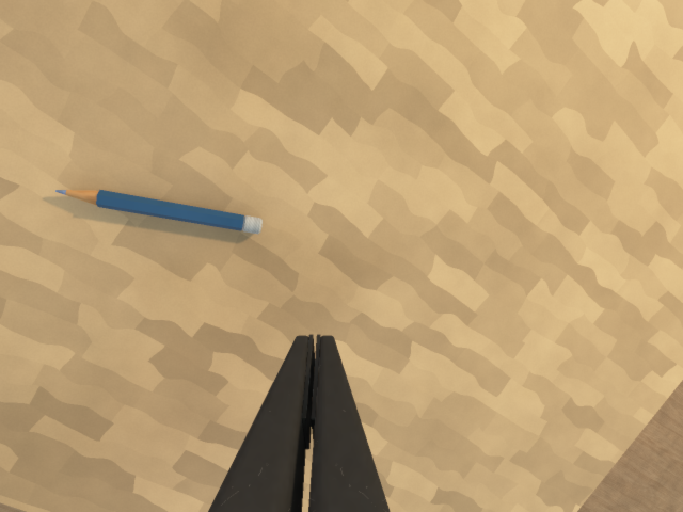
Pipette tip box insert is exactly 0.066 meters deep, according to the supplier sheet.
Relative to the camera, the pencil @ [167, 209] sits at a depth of 0.222 meters.
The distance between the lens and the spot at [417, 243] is 0.266 meters.
